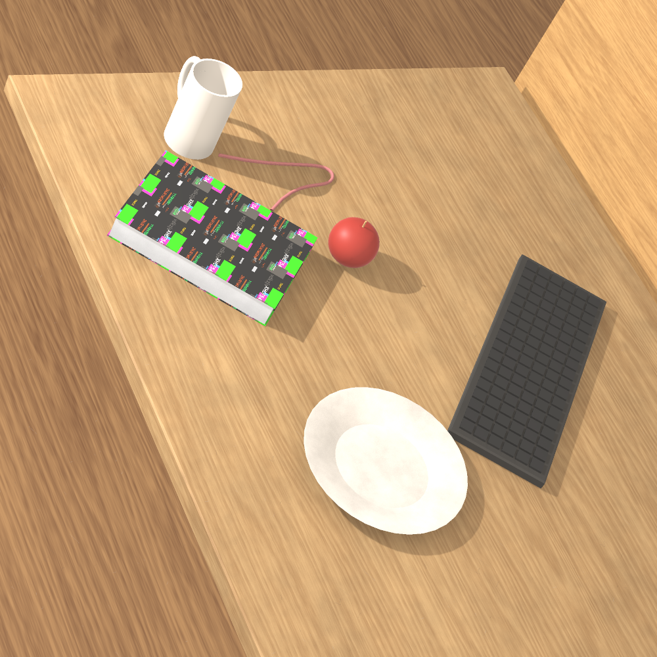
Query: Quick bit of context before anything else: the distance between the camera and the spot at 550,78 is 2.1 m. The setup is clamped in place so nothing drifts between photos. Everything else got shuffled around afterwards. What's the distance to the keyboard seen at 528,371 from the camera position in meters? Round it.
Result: 1.7 m
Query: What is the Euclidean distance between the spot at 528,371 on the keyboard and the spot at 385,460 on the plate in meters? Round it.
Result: 0.2 m
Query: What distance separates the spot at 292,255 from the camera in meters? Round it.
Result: 1.7 m
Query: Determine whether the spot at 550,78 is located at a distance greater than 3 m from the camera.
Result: no
